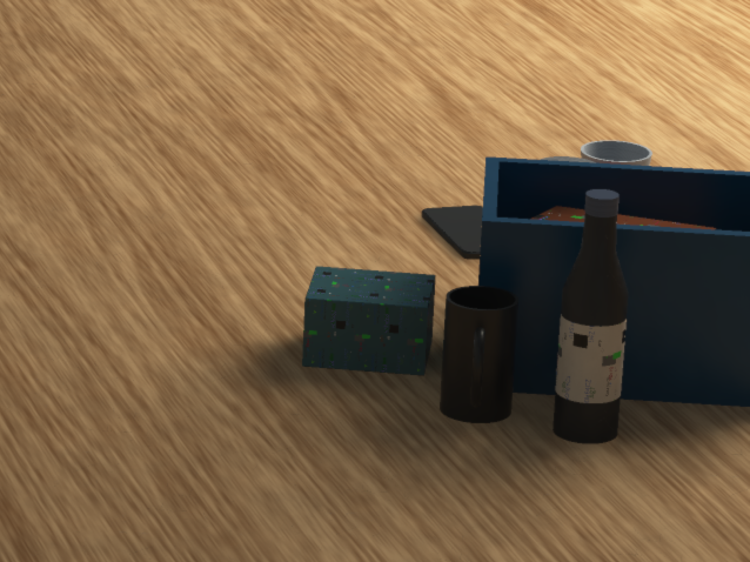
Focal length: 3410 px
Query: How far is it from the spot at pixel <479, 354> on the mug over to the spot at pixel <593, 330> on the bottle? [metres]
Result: ~0.11 m.
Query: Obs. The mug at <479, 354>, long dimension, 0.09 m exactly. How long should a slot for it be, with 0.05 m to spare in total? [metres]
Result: 0.14 m.
